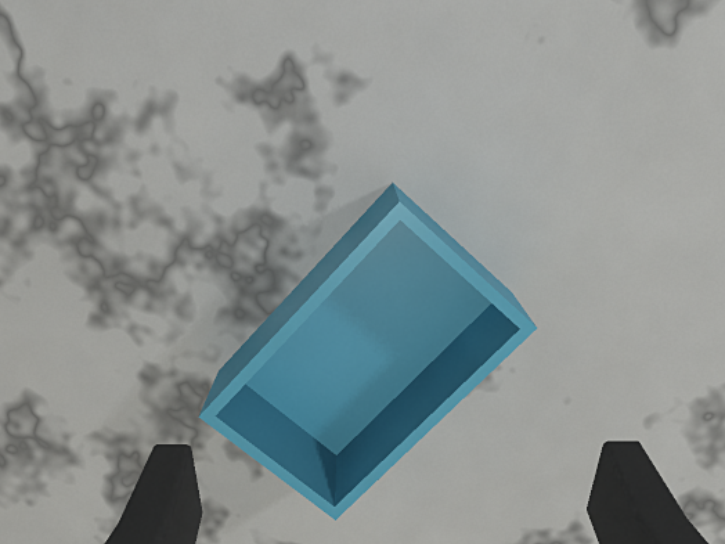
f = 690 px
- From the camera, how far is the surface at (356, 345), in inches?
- 10.1 inches
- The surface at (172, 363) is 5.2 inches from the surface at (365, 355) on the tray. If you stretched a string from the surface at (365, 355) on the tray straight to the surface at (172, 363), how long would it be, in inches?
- 5.2 inches
